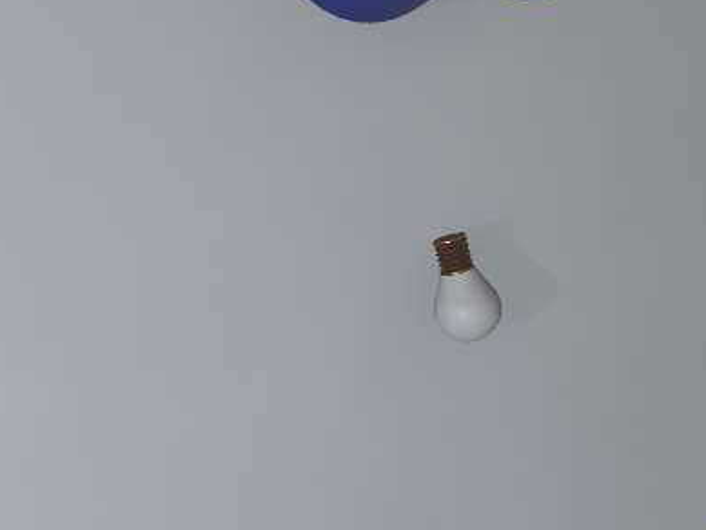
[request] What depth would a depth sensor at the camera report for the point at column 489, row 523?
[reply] About 439 millimetres
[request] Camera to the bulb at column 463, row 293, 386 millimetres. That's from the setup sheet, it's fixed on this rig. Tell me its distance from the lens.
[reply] 386 millimetres
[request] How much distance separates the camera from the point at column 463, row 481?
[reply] About 426 millimetres
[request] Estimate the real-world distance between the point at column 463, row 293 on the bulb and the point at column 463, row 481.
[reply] About 109 millimetres
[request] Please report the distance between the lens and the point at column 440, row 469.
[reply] About 422 millimetres
